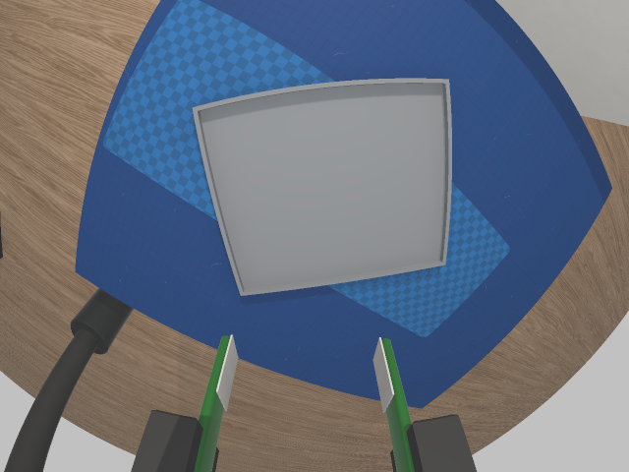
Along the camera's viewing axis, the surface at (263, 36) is 238 mm out.
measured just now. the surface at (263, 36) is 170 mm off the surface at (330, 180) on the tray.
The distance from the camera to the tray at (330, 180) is 299 mm.
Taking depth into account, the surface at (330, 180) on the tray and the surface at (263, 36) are 170 mm apart.
